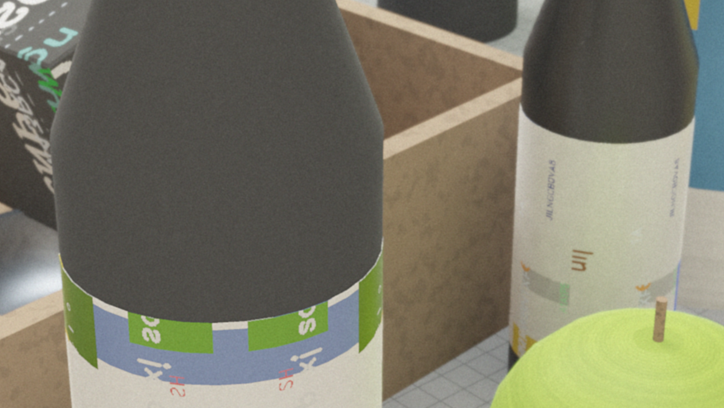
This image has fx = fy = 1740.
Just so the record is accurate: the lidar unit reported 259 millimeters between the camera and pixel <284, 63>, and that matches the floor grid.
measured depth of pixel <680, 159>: 396 millimeters.
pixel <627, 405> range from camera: 326 millimeters.
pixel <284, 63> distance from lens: 259 millimeters.
